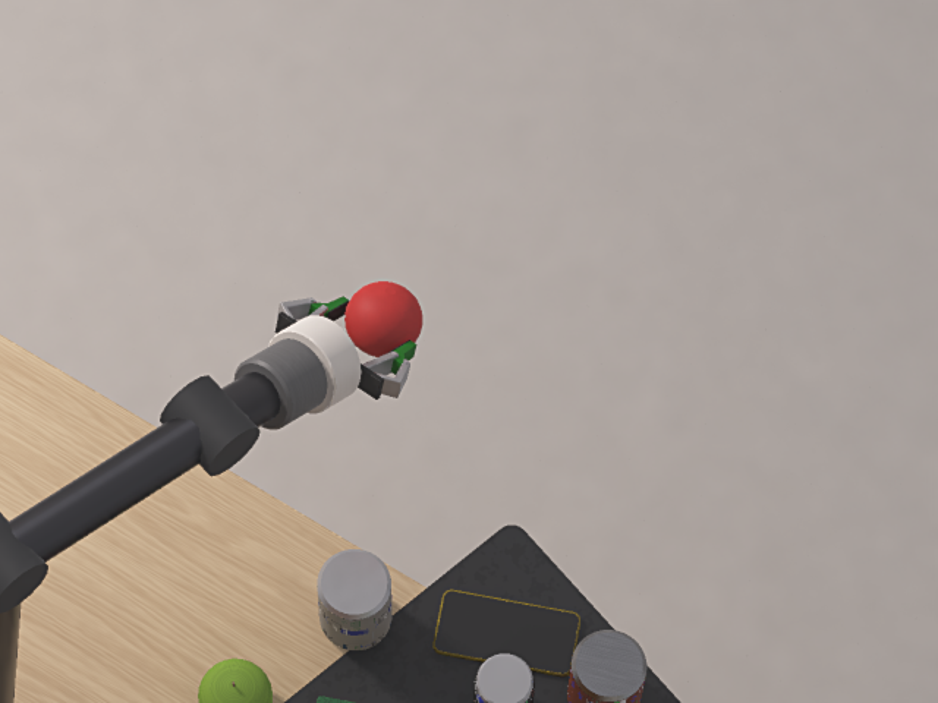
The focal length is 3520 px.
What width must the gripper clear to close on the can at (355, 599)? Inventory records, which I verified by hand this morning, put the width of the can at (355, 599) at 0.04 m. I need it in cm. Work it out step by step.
Physical span = 4.0 cm (given)
No estimate is needed, so the answer is 4.0 cm.
